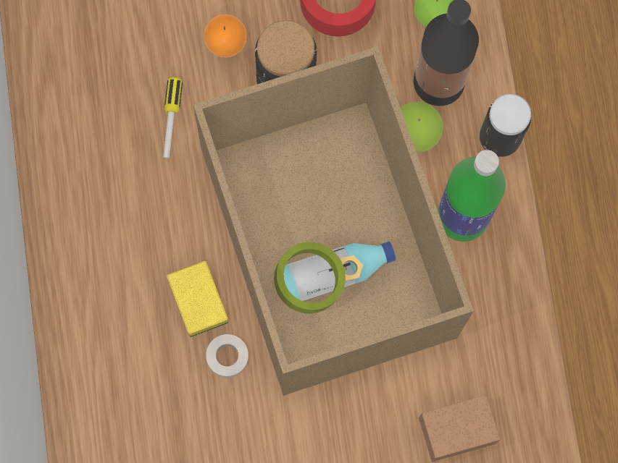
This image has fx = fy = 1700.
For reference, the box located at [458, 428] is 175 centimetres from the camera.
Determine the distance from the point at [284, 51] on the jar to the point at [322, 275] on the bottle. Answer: I get 24 centimetres.
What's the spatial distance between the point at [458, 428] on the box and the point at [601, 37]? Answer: It comes to 96 centimetres.
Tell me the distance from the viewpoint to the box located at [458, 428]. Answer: The depth is 175 centimetres.
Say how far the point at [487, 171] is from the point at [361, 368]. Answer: I get 29 centimetres.
